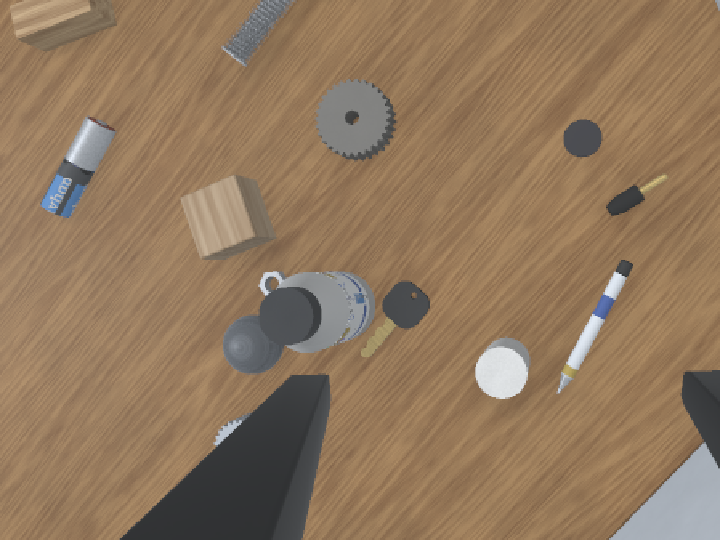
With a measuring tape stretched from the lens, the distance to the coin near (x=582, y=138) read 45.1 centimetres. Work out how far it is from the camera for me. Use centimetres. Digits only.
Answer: 45.1
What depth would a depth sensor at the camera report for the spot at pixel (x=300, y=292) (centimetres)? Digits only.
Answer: 39.7
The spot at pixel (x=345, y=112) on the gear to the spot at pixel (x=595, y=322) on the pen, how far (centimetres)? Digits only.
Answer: 23.3
